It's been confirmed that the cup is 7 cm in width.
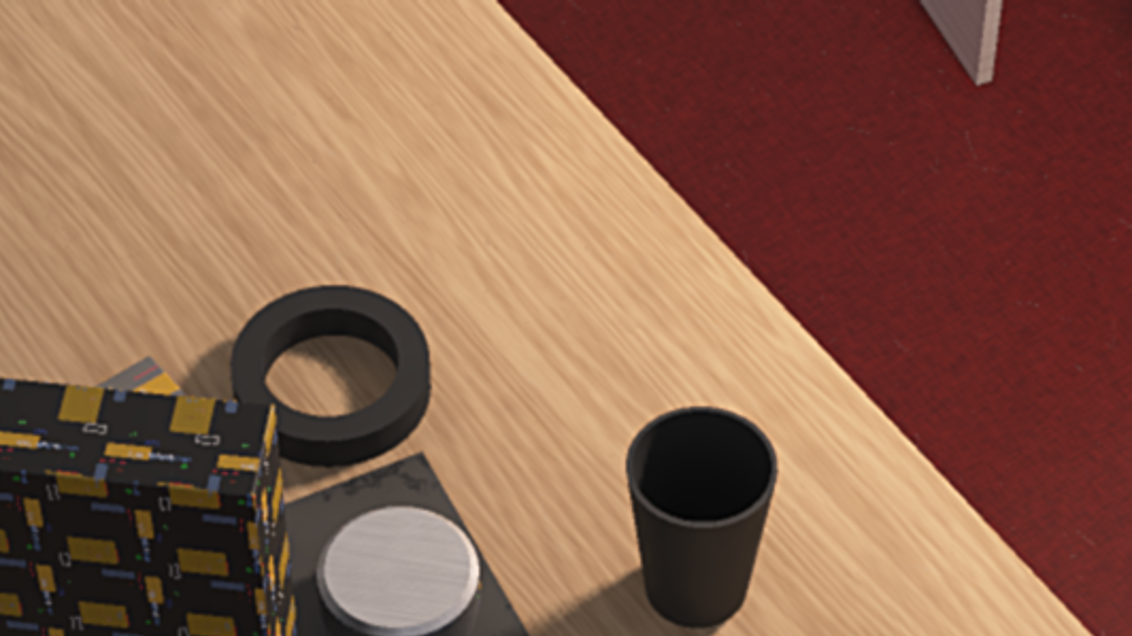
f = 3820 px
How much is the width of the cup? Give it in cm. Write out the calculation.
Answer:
Actual size = 7.0 cm (given)
Answer: 7.0 cm
